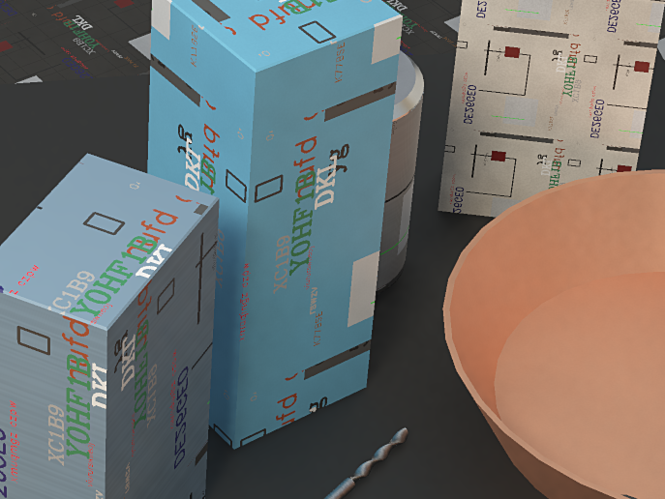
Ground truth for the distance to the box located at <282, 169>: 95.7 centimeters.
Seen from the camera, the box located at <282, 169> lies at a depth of 95.7 centimeters.
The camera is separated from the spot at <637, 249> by 113.2 centimeters.
